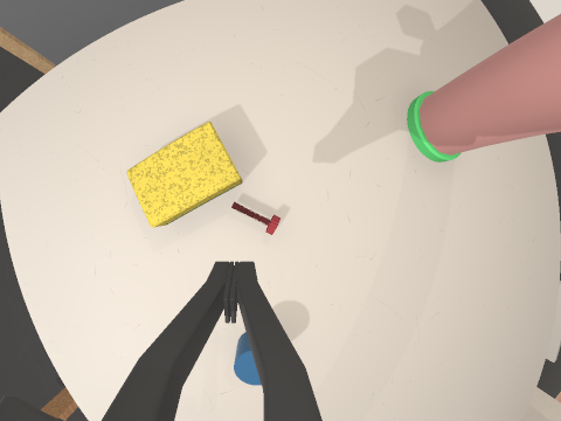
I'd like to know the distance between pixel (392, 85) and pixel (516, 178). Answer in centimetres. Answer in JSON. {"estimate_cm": 27.9}
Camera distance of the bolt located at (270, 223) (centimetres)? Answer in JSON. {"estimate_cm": 24.3}
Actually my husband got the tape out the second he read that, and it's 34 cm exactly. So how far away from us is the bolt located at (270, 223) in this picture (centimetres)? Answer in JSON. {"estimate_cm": 34}
